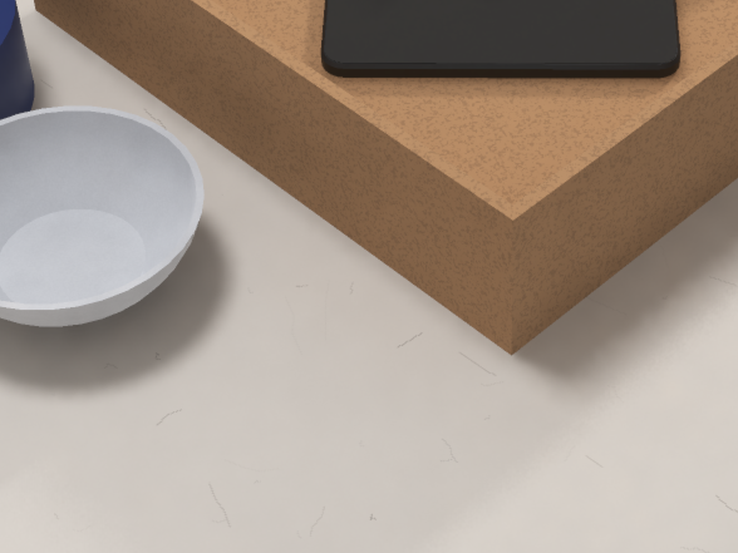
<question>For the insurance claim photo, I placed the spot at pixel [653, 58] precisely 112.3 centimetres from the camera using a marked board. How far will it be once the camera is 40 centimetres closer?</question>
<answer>72.3 centimetres.</answer>
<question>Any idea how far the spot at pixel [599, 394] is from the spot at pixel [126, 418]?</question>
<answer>22.5 centimetres.</answer>
